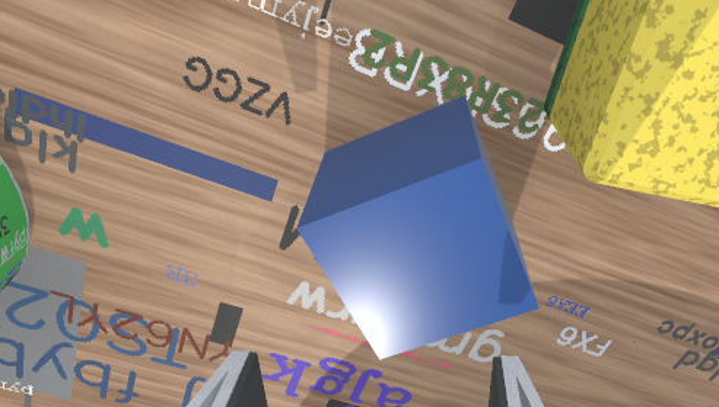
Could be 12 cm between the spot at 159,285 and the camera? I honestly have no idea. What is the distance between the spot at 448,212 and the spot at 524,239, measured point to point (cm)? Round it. 5 cm
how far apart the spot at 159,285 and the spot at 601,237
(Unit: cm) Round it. 13 cm
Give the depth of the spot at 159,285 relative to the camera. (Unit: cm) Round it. 16 cm
